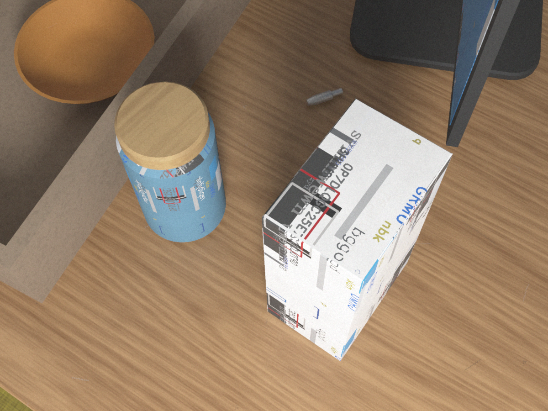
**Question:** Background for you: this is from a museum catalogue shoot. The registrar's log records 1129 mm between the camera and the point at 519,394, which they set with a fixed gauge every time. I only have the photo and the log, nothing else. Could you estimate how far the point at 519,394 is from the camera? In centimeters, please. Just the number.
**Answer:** 112.9

